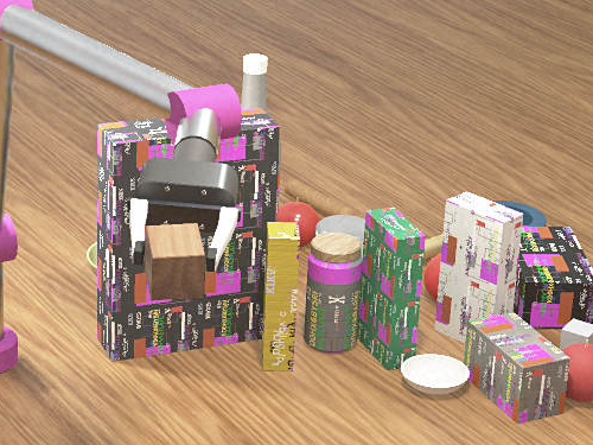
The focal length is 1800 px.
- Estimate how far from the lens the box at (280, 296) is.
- about 2.11 m
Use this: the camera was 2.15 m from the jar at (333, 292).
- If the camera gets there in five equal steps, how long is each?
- 0.43 m
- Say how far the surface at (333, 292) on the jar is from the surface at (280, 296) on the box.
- about 0.08 m
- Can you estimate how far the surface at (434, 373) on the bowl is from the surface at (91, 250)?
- about 0.49 m
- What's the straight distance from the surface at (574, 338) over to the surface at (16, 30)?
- about 0.79 m
